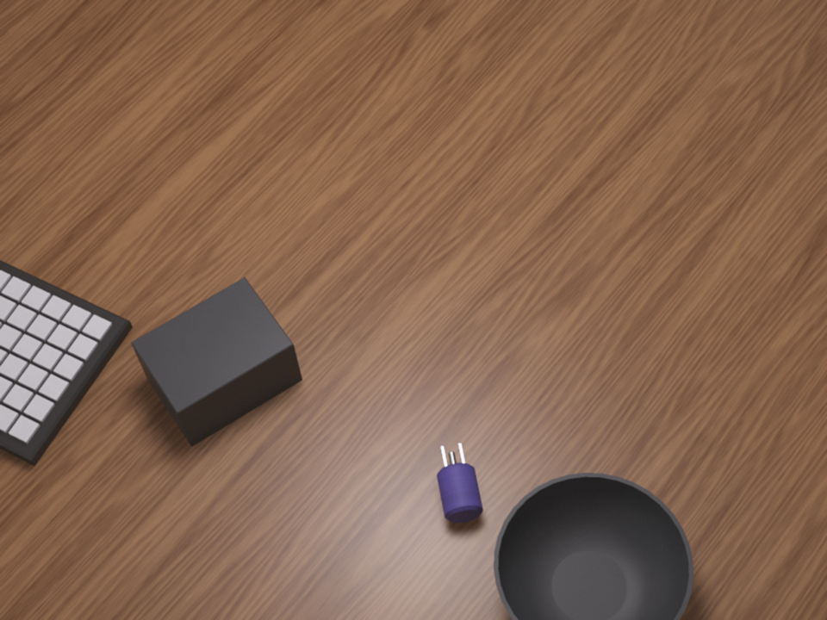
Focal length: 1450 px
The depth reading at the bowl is 100 cm.
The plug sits 101 cm from the camera.
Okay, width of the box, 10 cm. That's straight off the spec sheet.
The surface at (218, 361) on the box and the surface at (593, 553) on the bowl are 30 cm apart.
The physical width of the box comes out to 10 cm.
